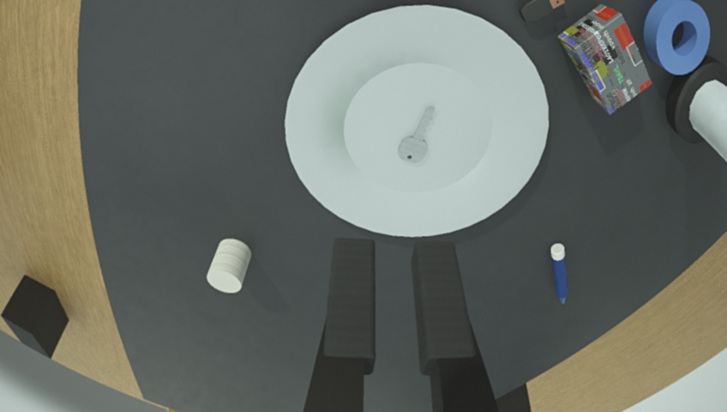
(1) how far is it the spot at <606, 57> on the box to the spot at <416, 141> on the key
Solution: 16.8 centimetres.
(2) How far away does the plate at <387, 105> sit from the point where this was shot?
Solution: 28.3 centimetres.
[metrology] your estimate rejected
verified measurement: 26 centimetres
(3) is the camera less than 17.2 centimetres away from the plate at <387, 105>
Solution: No.
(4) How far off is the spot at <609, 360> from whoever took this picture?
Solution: 193.9 centimetres.
